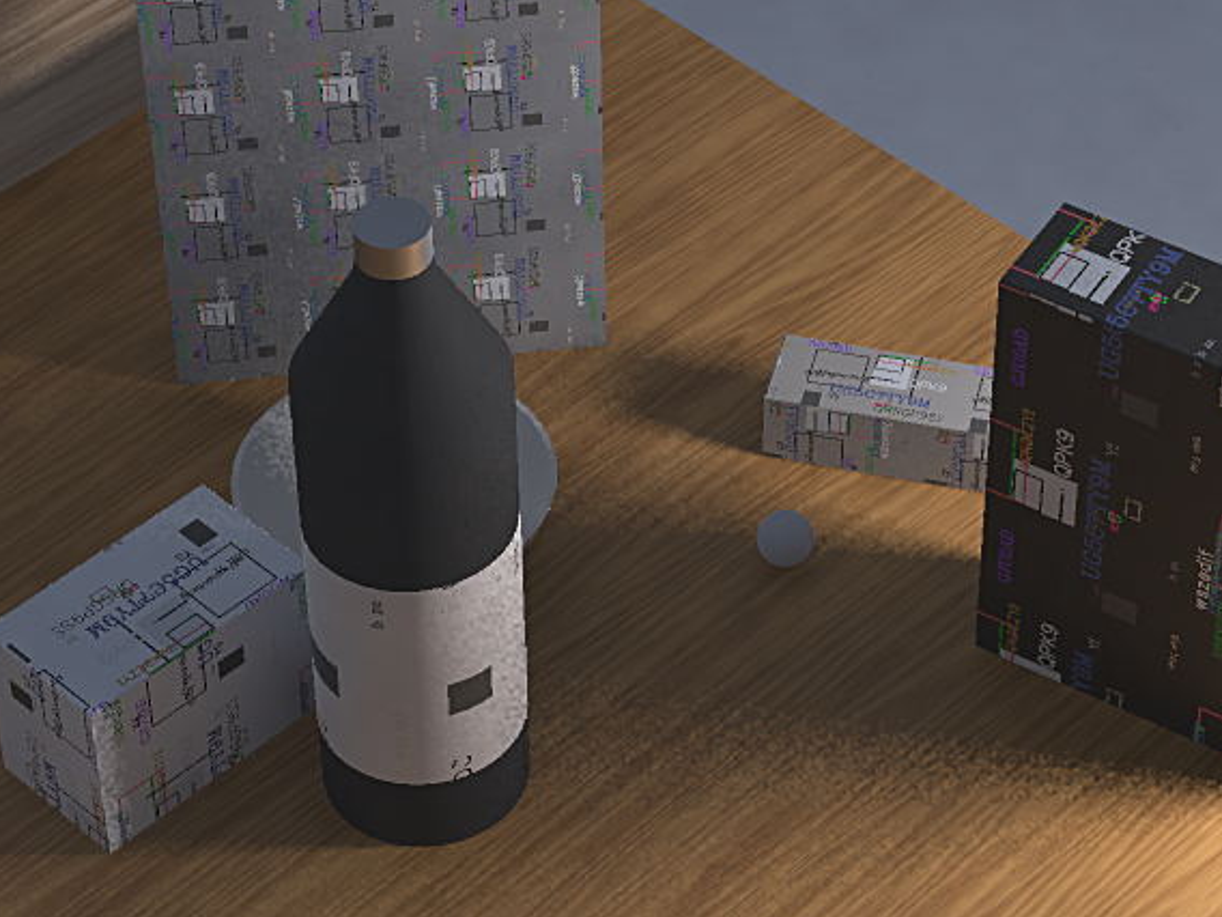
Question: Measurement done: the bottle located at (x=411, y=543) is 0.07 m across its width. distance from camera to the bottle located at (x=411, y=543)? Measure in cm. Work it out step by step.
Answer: Real span ~ 7.0 cm (as stated)
Edges: (301, 528), (518, 514)
Apparent span = sqrt((518 - 301)**2 + (528 - 514)**2) = 217 px
Focal length ~ 4310 px
Depth = focal length * real span / apparent span = 4310 * 7.0 / 217 = 139.0 cm
